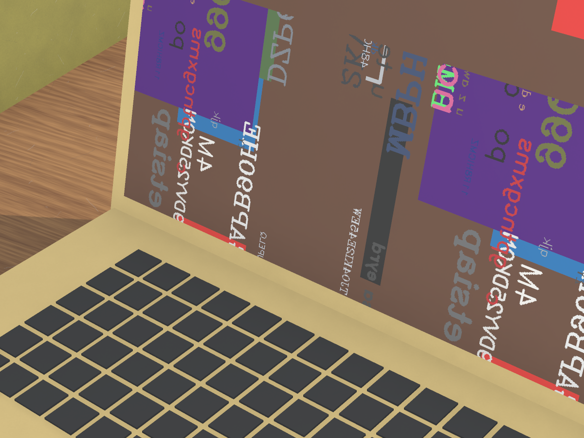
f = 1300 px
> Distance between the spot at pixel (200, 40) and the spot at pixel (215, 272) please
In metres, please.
They're about 0.11 m apart.
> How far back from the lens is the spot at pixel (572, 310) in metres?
The camera is 0.516 m from the spot at pixel (572, 310).
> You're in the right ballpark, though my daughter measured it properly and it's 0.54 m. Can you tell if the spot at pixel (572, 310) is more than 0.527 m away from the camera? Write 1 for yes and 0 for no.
1
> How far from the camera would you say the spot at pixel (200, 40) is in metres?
The camera is 0.64 m from the spot at pixel (200, 40).
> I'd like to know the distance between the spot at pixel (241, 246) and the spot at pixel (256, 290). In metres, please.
Straight line: 0.027 m.
